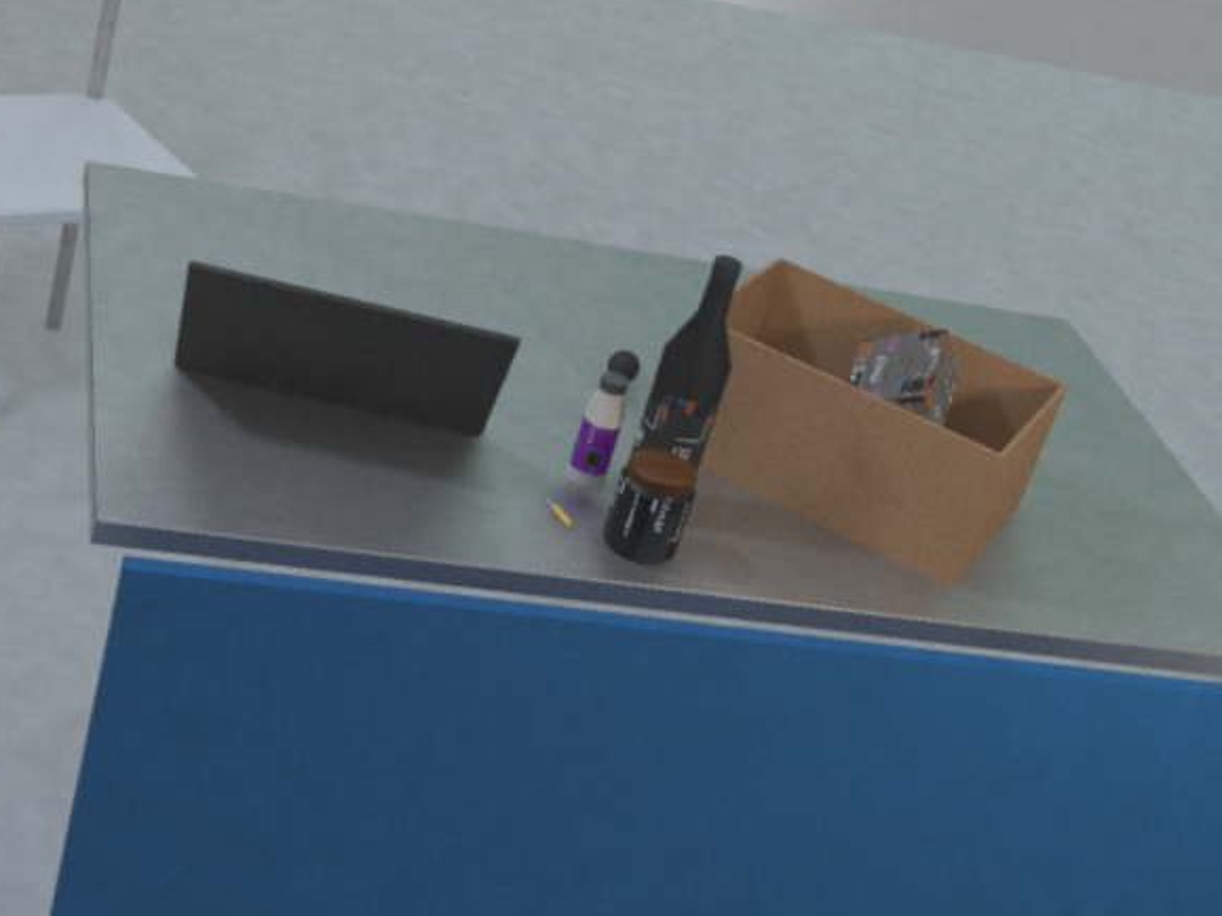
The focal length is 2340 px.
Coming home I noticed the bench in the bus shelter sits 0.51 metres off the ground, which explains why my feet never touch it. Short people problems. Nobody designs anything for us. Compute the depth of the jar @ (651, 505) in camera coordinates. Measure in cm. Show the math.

Physical span ≈ 11.9 cm
Opposite edges: (632, 561), (668, 452)
Span in pixels = √((668 - 632)² + (561 - 452)²) = 115 px
Distance from the camera = focal length · physical span / span in pixels = 2340 · 11.9 / 115 = 242.1 cm
